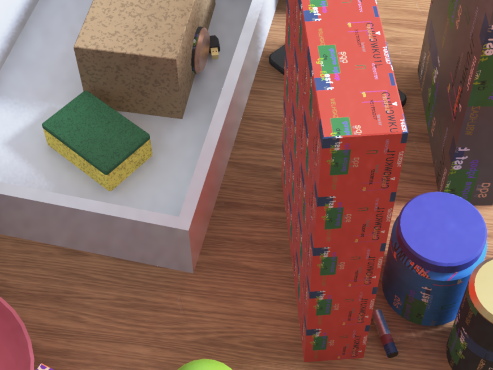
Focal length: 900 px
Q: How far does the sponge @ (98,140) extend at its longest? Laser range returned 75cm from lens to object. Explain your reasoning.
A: Depth = 75.0 cm (your figure)
Edges: (59, 110), (136, 168)
Size in pixels = √((136 - 59)² + (168 - 110)²) = 96 px
Actual size = depth × size in pixels / focal length = 75.0 × 96 / 900 = 8.0 cm
